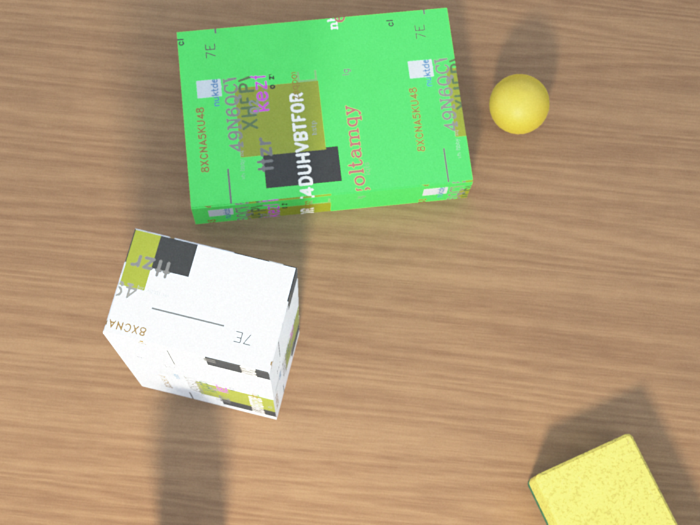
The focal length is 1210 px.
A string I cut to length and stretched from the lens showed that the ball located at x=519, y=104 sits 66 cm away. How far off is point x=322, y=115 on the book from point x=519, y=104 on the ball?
approx. 10.8 cm
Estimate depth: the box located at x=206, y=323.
approx. 52.1 cm
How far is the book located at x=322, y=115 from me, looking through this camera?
approx. 66 cm
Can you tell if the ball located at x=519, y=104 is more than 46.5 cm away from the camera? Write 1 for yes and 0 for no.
1
